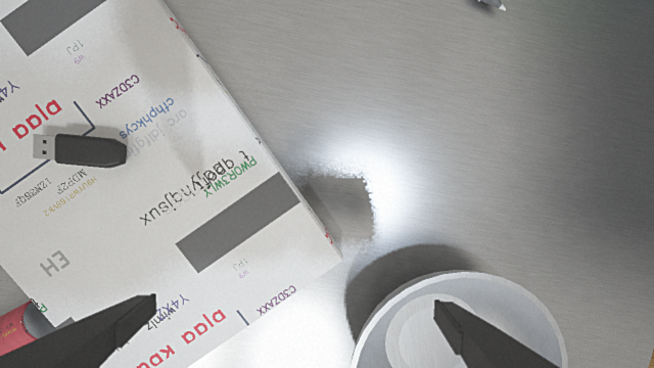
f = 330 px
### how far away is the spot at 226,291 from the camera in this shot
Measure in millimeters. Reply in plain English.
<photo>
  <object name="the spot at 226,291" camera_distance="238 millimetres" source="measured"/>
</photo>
No need to estimate: it's 238 millimetres.

